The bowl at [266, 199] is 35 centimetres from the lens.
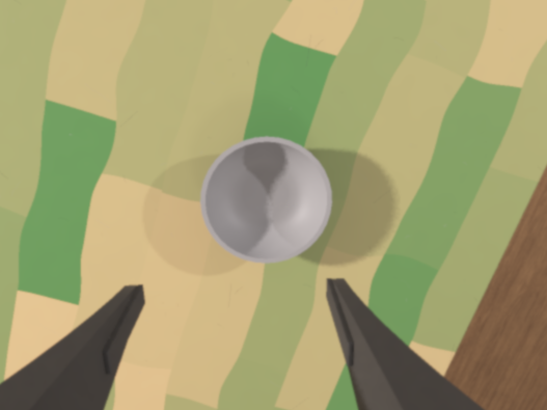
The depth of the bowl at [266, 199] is 35 centimetres.
